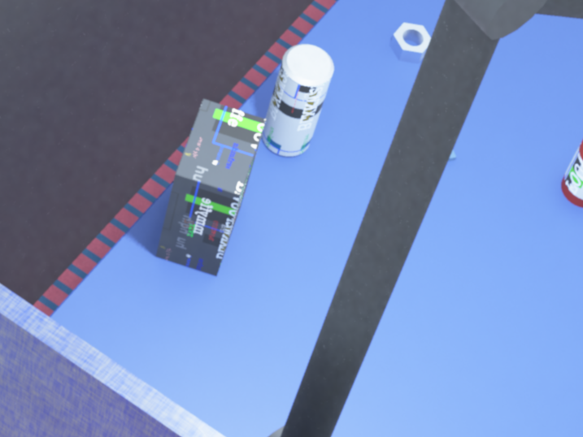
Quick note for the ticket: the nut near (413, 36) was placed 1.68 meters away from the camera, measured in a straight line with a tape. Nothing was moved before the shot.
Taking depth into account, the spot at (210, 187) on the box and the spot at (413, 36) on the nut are 0.32 meters apart.
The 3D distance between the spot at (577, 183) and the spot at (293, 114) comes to 0.24 meters.
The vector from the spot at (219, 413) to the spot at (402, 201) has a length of 0.47 meters.
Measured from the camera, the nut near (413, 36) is 1.68 meters away.
